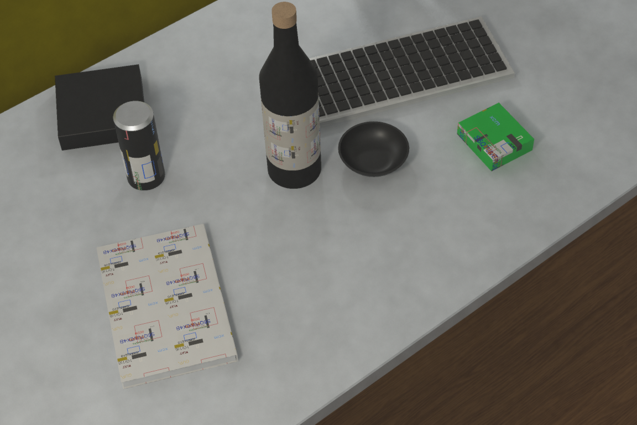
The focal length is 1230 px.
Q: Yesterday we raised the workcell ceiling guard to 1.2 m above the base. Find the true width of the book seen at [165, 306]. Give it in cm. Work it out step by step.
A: Depth ≈ 157.3 cm
Edges: (109, 318), (221, 291)
Size in pixels = sqrt((221 - 109)^2 + (318 - 291)^2) = 115 px
True size = depth * size in pixels / focal length = 157.3 * 115 / 1230 = 14.7 cm
